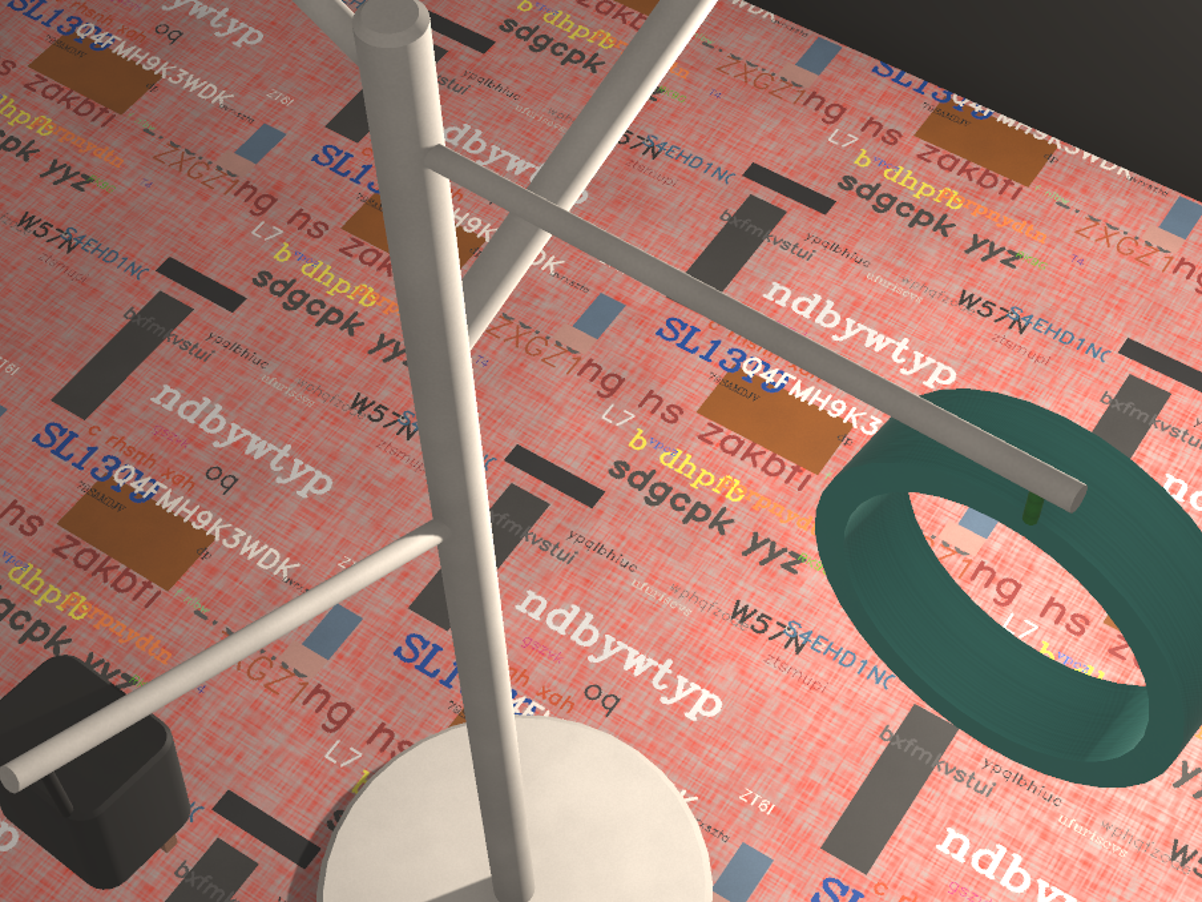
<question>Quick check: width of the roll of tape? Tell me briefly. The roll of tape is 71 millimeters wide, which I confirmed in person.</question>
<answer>The roll of tape has a width of 71 millimeters.</answer>
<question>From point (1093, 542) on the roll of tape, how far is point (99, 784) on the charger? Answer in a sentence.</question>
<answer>The 3D distance between point (1093, 542) on the roll of tape and point (99, 784) on the charger comes to 197 millimeters.</answer>
